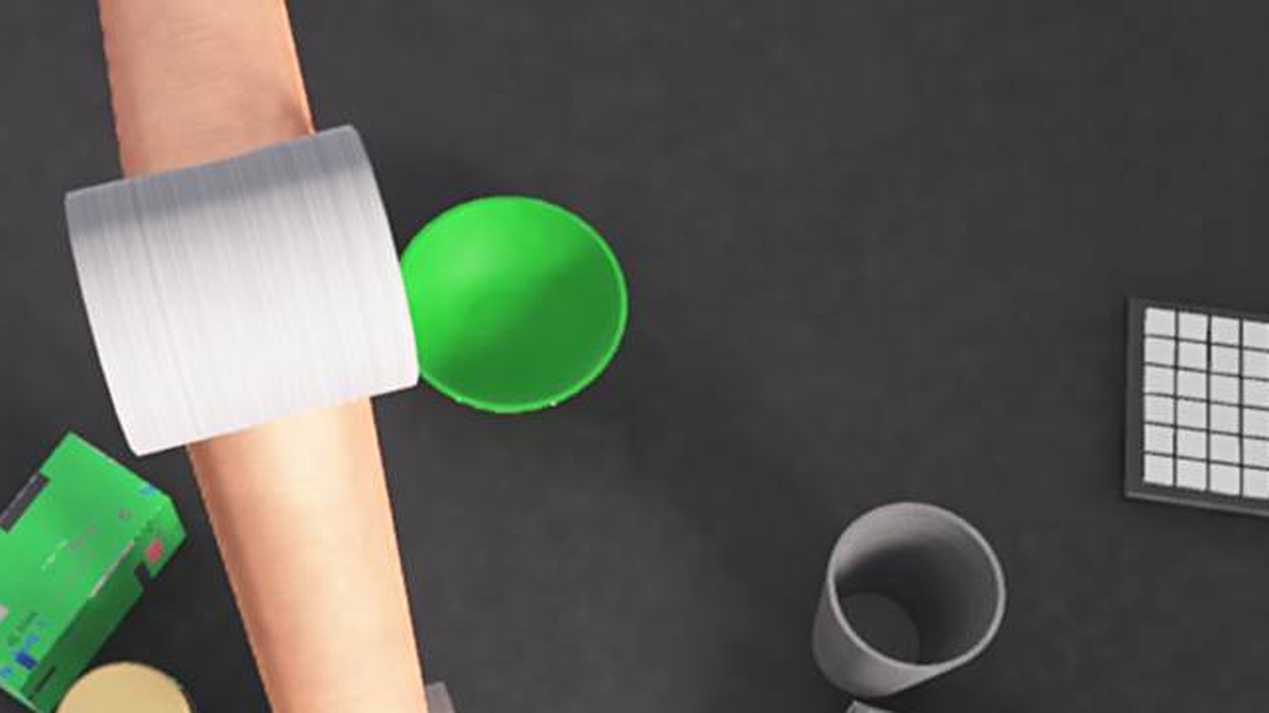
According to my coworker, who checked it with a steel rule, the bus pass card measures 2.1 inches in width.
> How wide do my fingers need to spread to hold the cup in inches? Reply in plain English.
The cup has a width of 4 inches.
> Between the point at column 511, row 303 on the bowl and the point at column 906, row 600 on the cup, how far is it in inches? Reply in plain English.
Straight-line distance, the point at column 906, row 600 on the cup to the point at column 511, row 303 on the bowl: 11.5 inches.
